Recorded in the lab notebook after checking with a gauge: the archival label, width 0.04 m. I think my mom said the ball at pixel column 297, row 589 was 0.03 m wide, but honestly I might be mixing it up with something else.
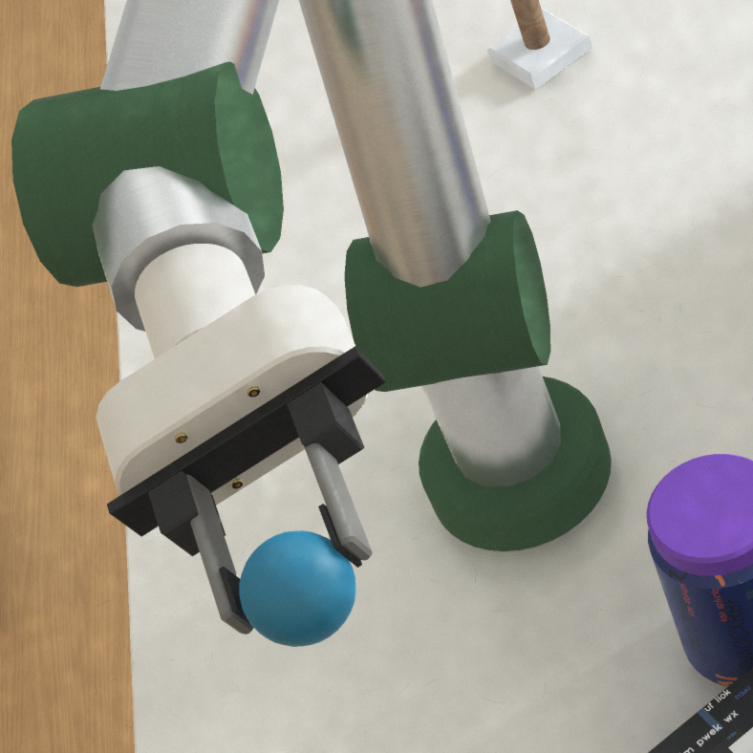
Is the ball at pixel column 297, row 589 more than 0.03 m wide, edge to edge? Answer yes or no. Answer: Yes
